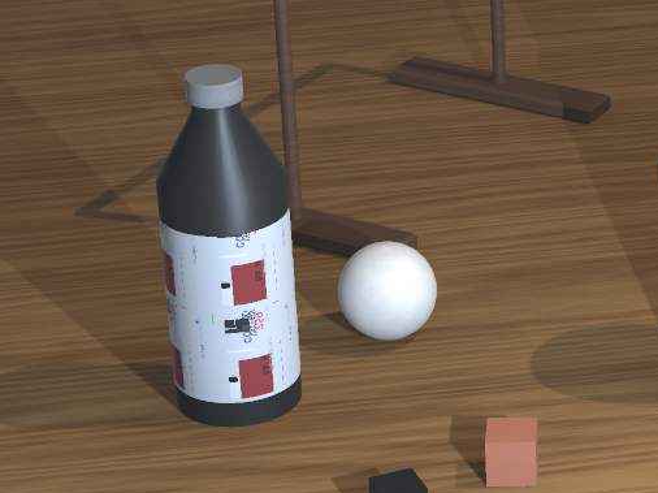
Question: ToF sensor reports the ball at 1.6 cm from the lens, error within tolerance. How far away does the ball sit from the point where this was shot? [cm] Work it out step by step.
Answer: 1.6 cm can't be right, so I'll go by the picture.
Actual size ≈ 5.6 cm
Opposite edges: (338, 291), (436, 291)
Size in pixels = 436 − 338 = 98 px
Focal length ≈ 2750 px
Depth = focal length × actual size / size in pixels = 2750 × 5.6 / 98 = 157.1 cm
